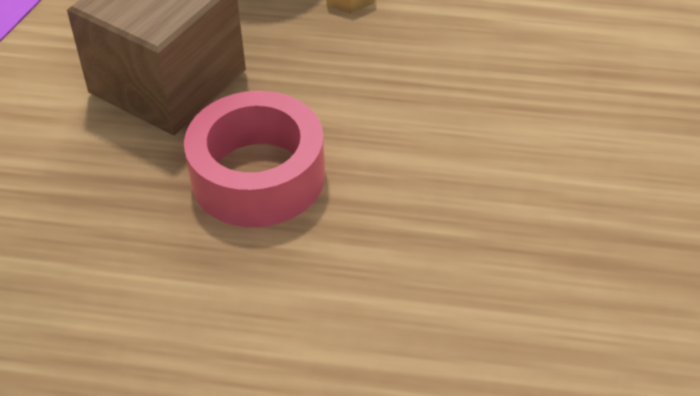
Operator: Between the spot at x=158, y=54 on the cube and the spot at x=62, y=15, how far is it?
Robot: 0.098 metres
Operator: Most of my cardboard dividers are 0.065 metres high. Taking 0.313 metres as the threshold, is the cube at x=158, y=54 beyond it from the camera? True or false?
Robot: true
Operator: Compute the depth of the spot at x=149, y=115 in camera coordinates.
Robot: 0.429 metres
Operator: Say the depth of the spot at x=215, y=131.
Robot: 0.41 metres
